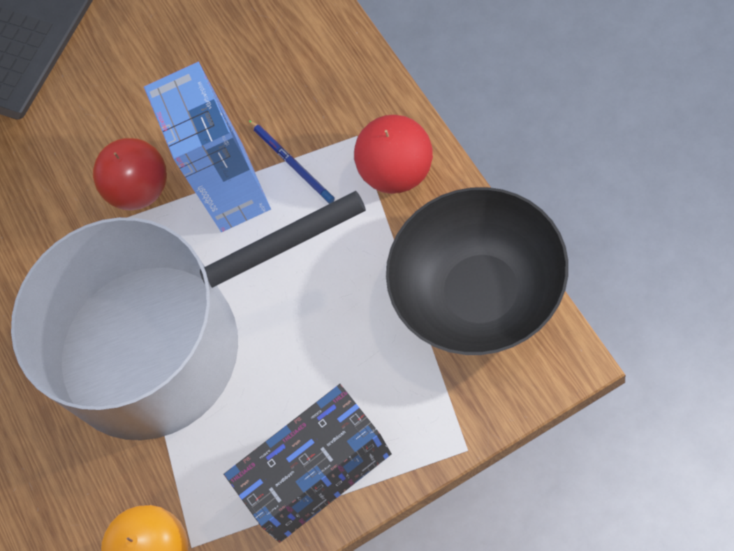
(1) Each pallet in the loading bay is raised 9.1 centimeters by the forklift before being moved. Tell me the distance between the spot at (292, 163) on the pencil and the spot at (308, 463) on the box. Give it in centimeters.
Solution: 36.4 centimeters
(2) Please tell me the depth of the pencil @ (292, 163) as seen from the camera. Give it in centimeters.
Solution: 136.5 centimeters
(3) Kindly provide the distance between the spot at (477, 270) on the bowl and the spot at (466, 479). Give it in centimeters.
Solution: 21.4 centimeters
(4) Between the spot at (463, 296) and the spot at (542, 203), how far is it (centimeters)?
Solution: 95.6 centimeters
